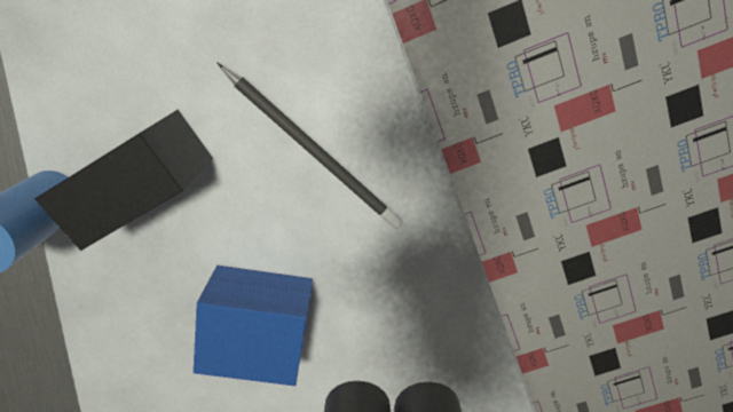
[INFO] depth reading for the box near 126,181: 26 cm
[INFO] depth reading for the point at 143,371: 38 cm
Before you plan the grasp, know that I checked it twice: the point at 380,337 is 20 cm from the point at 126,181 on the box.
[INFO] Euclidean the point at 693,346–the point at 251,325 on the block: 135 cm
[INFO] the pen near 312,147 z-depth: 31 cm
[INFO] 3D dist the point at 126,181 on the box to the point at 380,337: 20 cm
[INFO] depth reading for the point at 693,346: 129 cm
